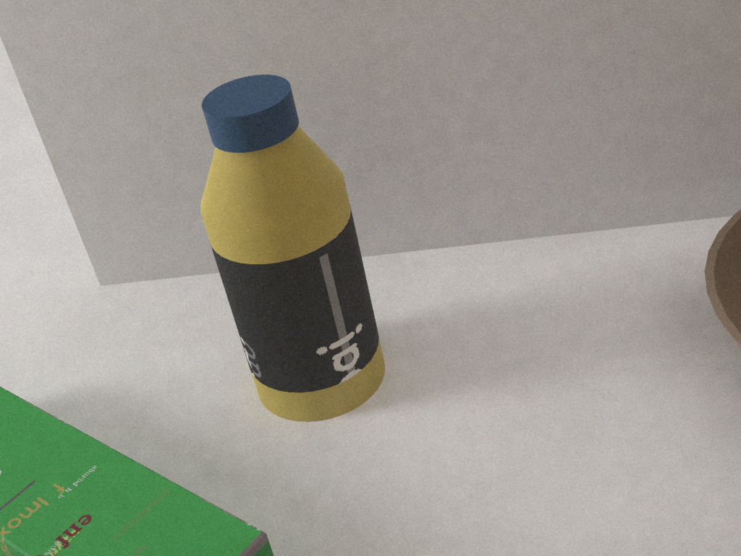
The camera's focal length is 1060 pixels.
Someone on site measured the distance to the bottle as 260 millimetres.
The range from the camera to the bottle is 260 millimetres.
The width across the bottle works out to 36 millimetres.
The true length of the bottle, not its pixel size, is 95 millimetres.
